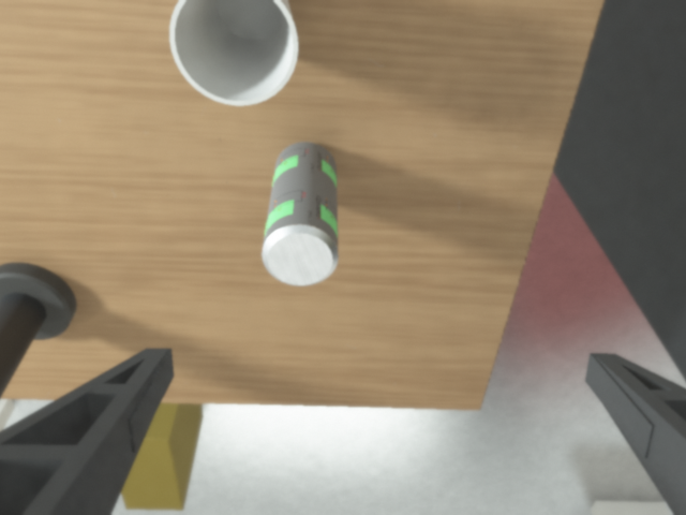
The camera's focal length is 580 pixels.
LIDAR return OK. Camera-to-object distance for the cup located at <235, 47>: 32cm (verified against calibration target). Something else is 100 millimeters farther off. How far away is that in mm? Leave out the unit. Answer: 420
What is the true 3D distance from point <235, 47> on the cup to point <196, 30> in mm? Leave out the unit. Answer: 32
